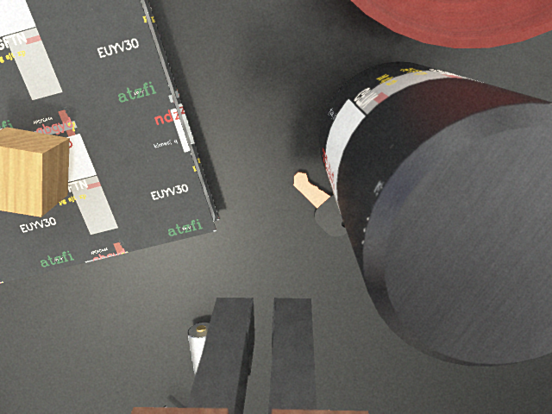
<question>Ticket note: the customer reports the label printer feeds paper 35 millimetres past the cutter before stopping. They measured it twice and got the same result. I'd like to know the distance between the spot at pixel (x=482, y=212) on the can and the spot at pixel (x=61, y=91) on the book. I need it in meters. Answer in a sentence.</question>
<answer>Measured point to point, the spot at pixel (x=482, y=212) on the can and the spot at pixel (x=61, y=91) on the book are 0.17m apart.</answer>
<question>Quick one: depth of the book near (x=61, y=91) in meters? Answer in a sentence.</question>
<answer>The distance from the camera to the book near (x=61, y=91) is 0.199m.</answer>
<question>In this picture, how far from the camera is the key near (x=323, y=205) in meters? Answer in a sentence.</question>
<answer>The range from the camera to the key near (x=323, y=205) is 0.23m.</answer>
